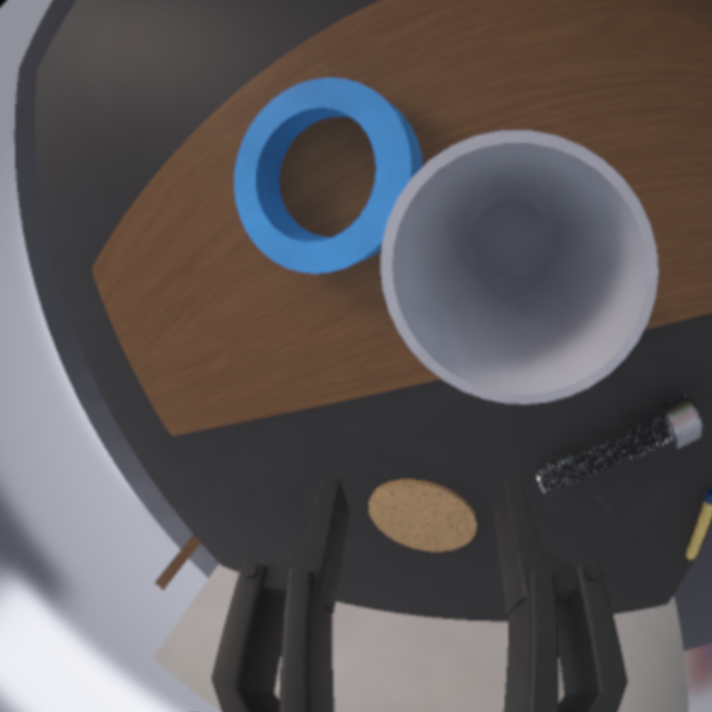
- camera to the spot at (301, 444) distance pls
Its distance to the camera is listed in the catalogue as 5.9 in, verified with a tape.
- It's 5.9 in, as stated.
